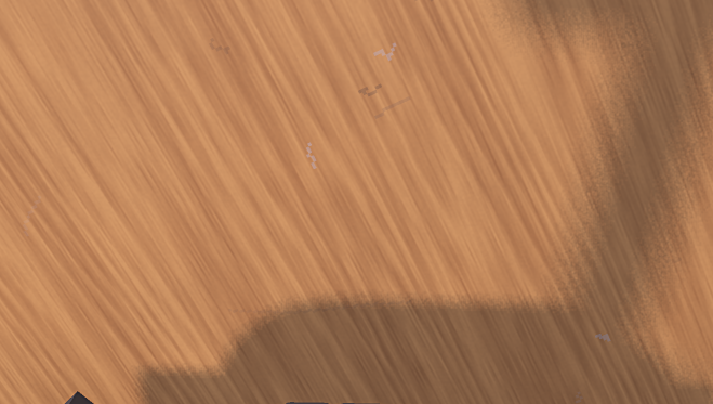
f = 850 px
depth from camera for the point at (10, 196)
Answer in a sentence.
The depth is 18.3cm.
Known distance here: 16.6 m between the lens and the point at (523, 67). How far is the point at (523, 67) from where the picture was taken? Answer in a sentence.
Roughly 16.6cm. The 16.6 m figure must have the wrong number or unit.
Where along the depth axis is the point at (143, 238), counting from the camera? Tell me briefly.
Somewhere near 18.4cm.
